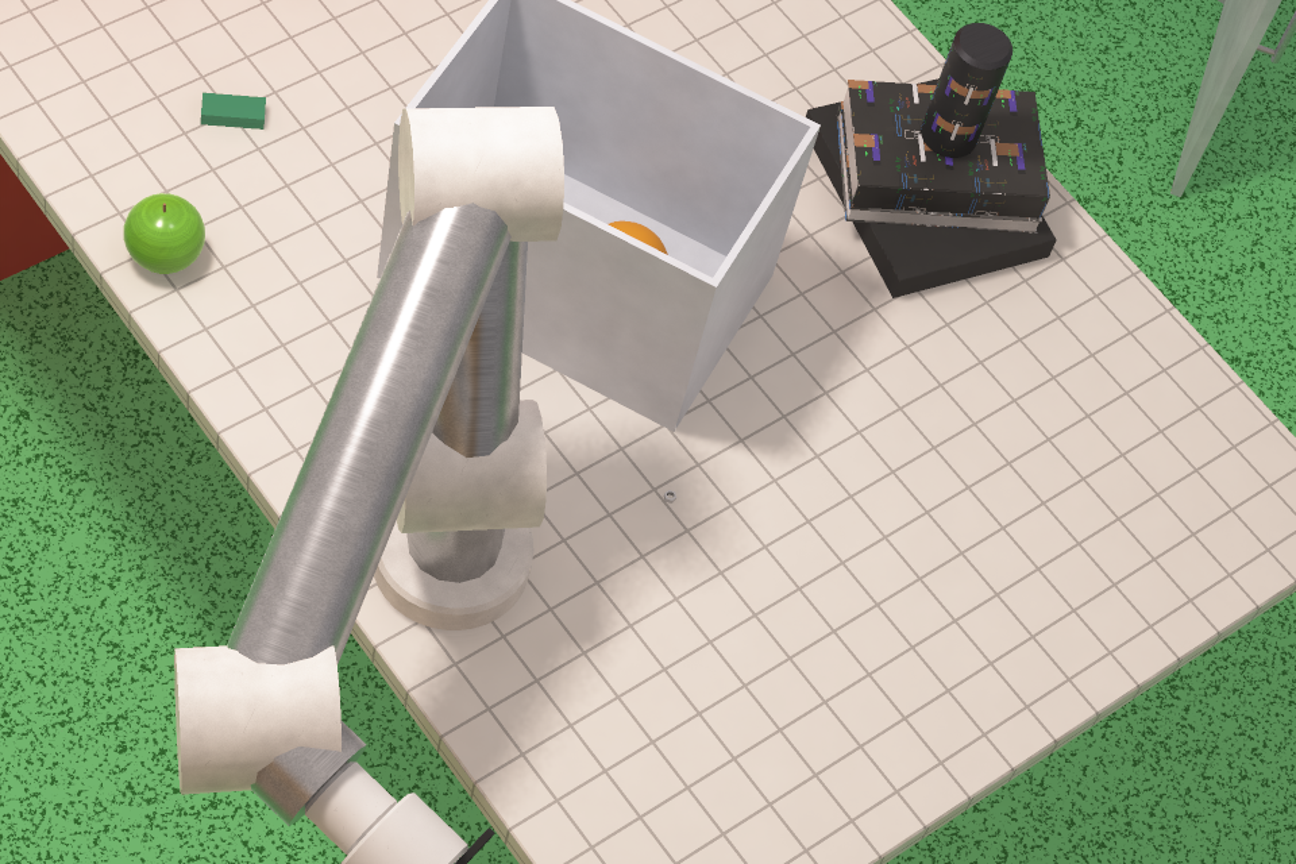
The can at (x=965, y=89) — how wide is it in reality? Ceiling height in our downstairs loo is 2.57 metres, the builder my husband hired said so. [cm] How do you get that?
Depth ≈ 243.5 cm
Edge pixels: (939, 79), (992, 101)
Span in the image = √((992 - 939)² + (101 - 79)²) = 57 px
Focal length ≈ 2750 px
True span = depth · span in the image / focal length = 243.5 · 57 / 2750 = 5.0 cm
